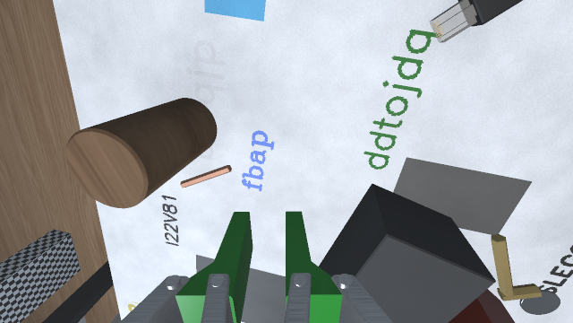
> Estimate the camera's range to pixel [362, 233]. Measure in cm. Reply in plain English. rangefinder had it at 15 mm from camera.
I think there's been a mix-up: it looks like 14.7 centimetres, not 15 mm.
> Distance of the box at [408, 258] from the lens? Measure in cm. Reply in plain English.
Estimated at 12.2 centimetres.
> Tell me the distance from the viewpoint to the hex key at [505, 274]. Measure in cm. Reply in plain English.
Estimated at 16.8 centimetres.
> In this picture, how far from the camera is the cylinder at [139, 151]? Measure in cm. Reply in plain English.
It's roughly 10.2 centimetres from the lens.
